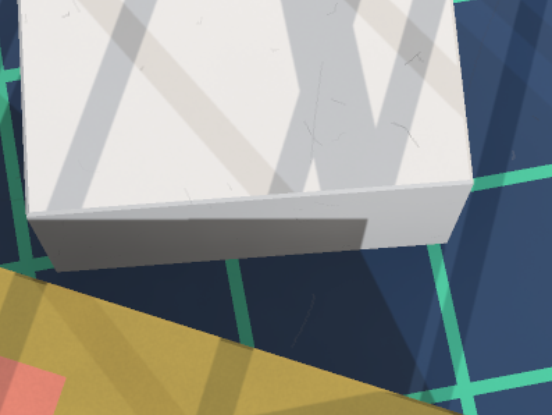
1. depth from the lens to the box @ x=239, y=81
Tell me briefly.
Approximately 38.8 cm.
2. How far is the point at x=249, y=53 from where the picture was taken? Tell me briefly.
Maybe 39 cm.
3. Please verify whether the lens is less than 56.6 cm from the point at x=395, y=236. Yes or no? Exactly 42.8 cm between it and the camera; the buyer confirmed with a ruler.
yes
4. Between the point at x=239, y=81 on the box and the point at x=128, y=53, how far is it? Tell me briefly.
I get 2.6 cm.
